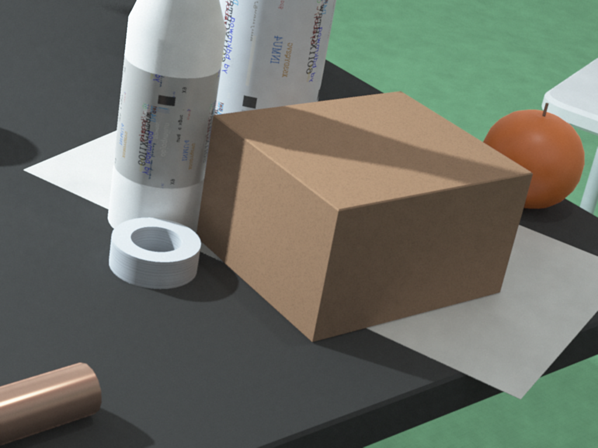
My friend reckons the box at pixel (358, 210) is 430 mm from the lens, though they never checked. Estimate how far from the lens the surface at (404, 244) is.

742 mm

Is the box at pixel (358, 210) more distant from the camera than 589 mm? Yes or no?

Yes

